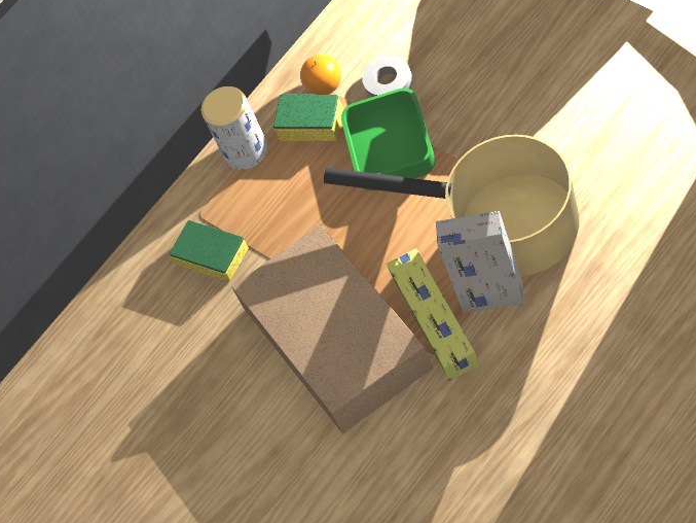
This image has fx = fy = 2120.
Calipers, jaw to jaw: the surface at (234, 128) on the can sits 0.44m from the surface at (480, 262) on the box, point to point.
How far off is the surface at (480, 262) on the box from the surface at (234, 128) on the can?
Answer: 0.44m
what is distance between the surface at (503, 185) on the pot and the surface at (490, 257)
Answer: Approx. 0.23m
